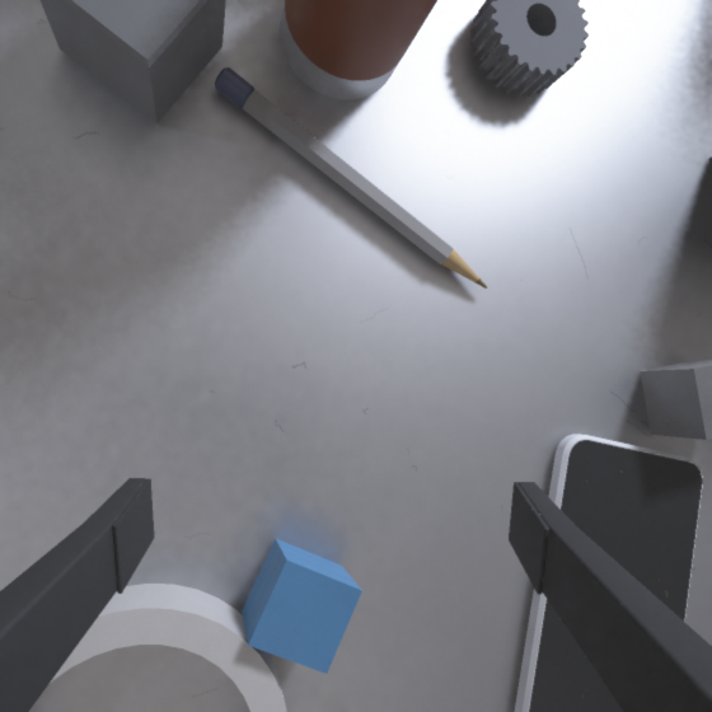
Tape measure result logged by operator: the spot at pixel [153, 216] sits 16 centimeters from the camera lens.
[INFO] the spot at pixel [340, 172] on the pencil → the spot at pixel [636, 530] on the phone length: 15 centimeters
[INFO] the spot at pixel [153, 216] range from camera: 16 centimeters
